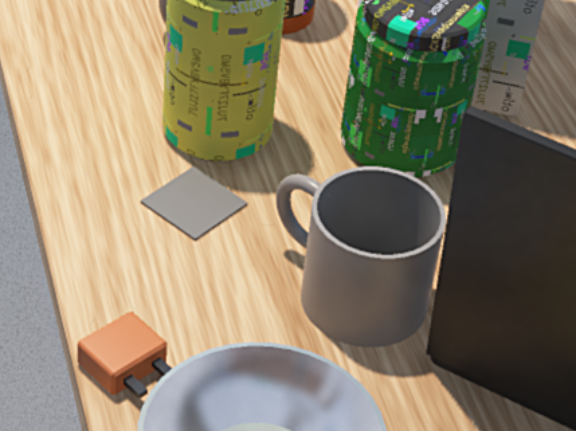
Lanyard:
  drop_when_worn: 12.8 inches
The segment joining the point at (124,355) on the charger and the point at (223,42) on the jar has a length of 8.8 inches.
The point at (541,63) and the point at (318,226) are 13.9 inches apart.
